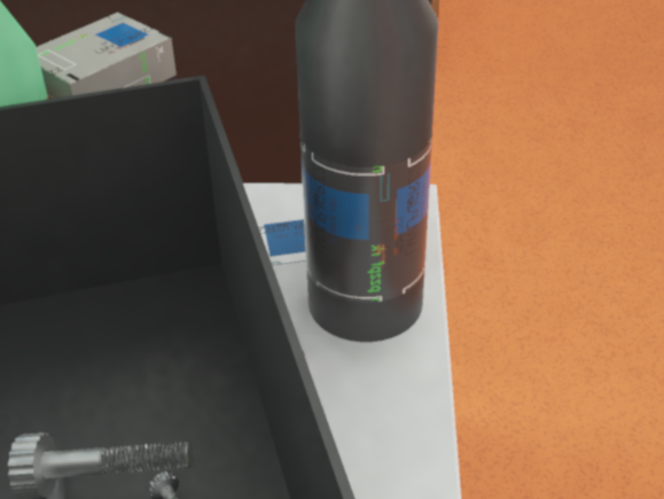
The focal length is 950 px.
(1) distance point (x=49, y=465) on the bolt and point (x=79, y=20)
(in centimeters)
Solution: 71.4
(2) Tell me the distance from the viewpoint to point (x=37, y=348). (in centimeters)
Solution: 69.4
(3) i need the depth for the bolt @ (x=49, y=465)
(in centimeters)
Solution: 56.7
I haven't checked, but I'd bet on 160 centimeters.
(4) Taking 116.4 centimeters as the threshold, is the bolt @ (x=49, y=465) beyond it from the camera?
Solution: no
